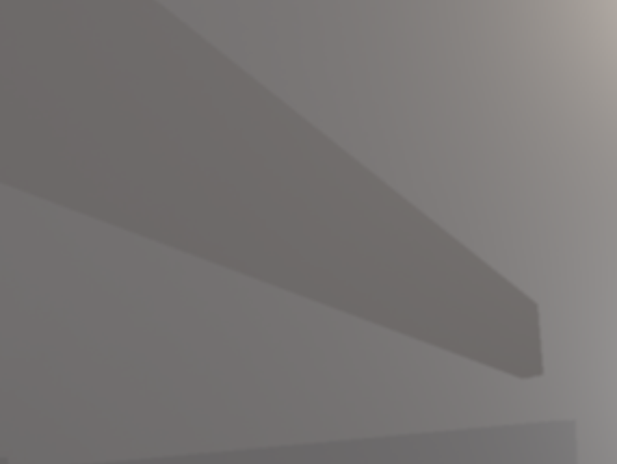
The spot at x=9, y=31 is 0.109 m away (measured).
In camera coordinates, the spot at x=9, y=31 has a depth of 0.109 m.
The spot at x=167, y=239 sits 0.12 m from the camera.
